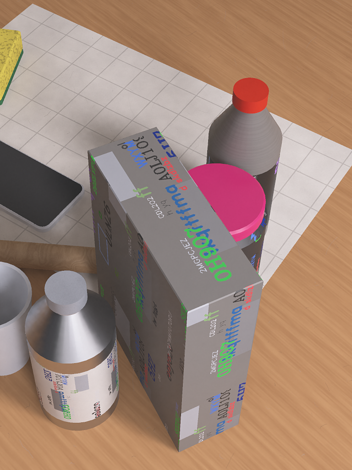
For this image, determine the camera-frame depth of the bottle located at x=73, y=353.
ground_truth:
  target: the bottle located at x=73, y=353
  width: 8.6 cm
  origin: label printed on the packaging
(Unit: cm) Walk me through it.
Actual span = 8.6 cm (from the question)
Opposite edges: (29, 354), (116, 346)
Span in the image = sqrt((116 - 29)**2 + (354 - 346)**2) = 87 px
Focal length ~ 890 px
Distance = focal length * actual span / span in the image = 890 * 8.6 / 87 = 88.0 cm
